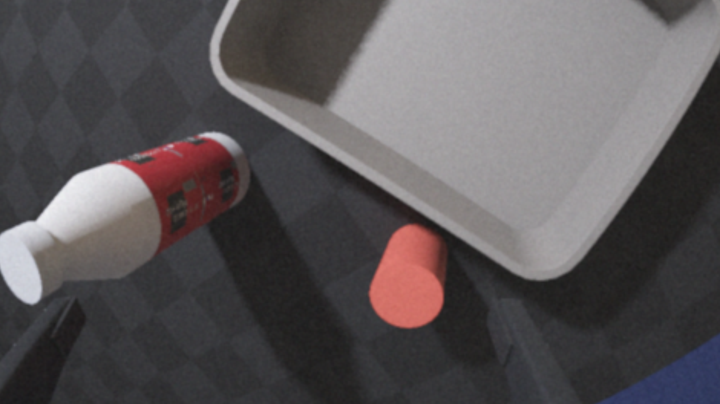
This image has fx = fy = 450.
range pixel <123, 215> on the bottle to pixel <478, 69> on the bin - 194 millimeters
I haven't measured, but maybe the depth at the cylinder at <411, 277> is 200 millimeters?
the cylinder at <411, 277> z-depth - 219 millimeters
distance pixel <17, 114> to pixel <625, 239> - 495 millimeters
